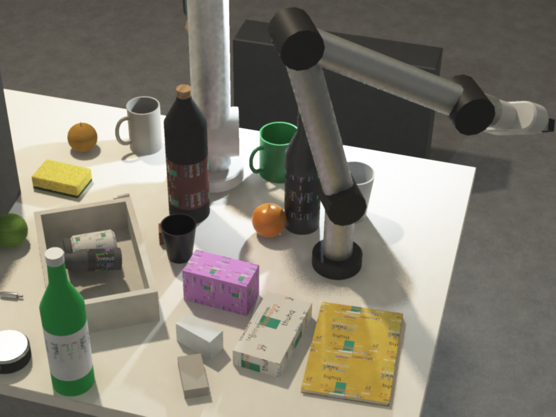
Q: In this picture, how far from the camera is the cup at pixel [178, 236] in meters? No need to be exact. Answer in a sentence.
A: The distance between the lens and the cup at pixel [178, 236] is 2.1 m.
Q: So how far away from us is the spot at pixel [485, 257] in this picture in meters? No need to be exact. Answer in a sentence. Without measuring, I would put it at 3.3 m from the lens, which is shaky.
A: The spot at pixel [485, 257] sits 3.5 m from the camera.
